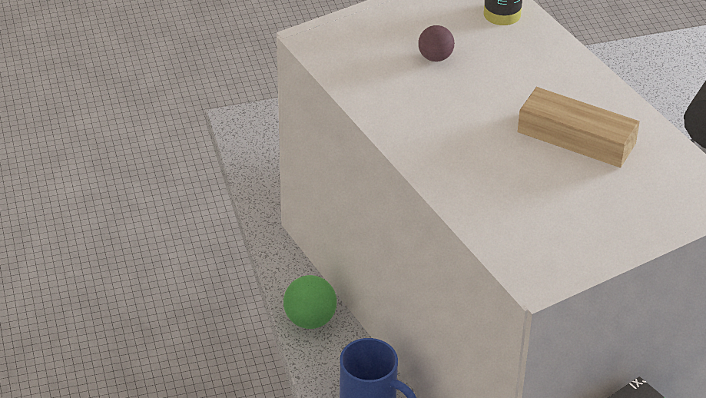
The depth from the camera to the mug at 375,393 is 1.92 m.
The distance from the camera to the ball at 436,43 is 1.93 m.
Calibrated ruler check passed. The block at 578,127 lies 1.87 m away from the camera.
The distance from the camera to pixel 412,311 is 1.97 m.
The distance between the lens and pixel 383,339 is 2.09 m.
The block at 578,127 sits 1.87 m from the camera.
